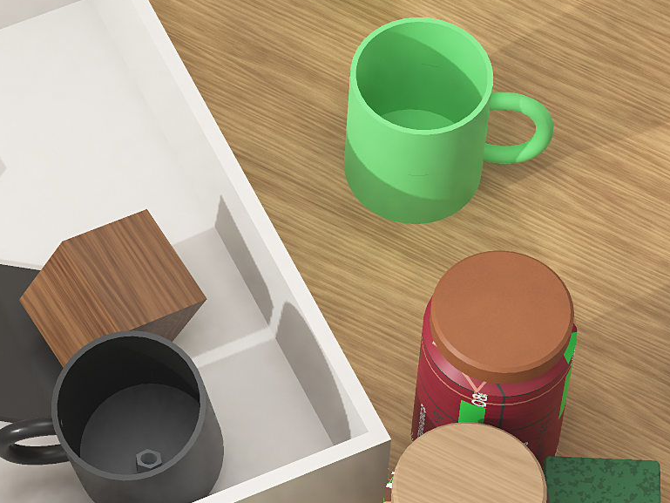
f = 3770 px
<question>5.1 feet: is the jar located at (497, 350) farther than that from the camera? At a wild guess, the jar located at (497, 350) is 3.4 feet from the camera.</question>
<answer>yes</answer>
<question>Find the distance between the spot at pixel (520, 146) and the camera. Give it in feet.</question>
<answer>about 6.9 feet</answer>
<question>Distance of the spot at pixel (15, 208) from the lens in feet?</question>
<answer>about 6.9 feet</answer>
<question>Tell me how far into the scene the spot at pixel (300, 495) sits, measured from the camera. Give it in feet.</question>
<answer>about 6.4 feet</answer>
